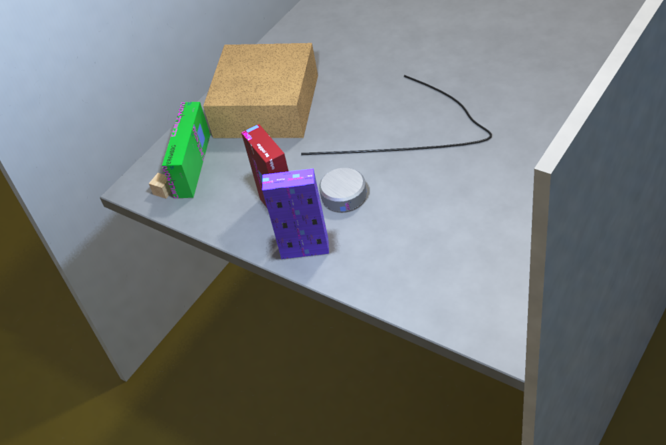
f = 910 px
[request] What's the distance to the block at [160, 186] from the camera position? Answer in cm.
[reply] 171 cm.
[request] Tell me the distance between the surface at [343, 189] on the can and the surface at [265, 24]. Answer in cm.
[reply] 102 cm.
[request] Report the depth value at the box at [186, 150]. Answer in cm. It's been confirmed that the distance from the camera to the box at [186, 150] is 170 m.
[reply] It looks closer to 169 cm, so I'd double-check that 170 m.
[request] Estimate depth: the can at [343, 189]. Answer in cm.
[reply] 164 cm.
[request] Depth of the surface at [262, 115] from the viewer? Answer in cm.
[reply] 177 cm.
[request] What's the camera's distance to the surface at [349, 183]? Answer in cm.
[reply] 165 cm.
